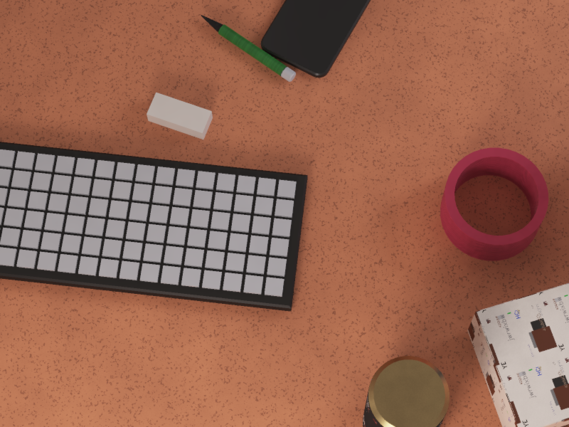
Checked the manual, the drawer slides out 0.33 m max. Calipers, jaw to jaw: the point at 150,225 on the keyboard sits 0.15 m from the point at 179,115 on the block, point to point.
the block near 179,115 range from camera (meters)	1.82
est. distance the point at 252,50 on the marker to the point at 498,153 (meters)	0.35
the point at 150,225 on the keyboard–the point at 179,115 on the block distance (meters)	0.15
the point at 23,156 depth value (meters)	1.8
